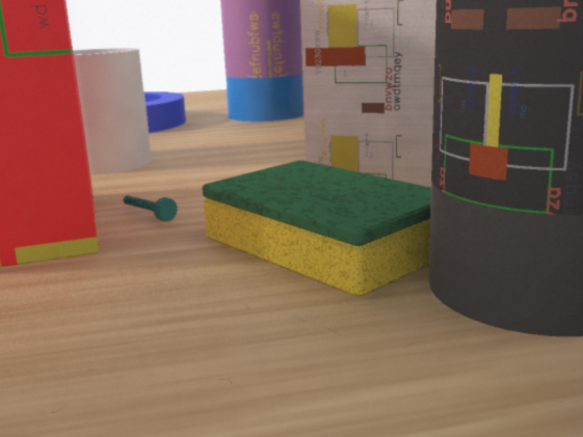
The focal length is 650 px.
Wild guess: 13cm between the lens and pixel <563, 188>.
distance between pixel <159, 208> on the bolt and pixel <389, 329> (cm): 15.2
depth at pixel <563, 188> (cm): 18.8
